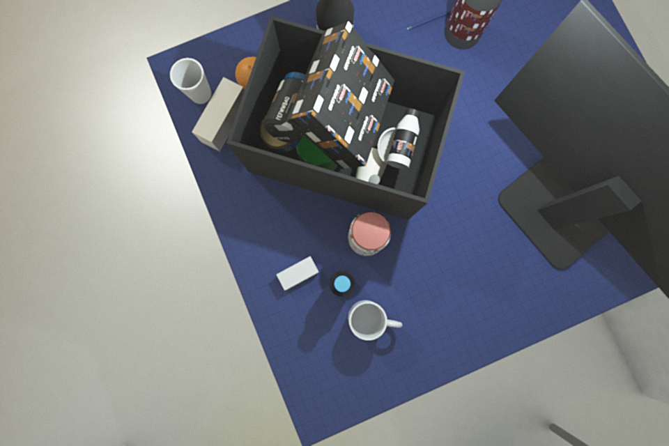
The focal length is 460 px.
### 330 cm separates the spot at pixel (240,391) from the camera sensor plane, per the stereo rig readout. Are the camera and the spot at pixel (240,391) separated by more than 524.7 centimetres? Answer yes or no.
no

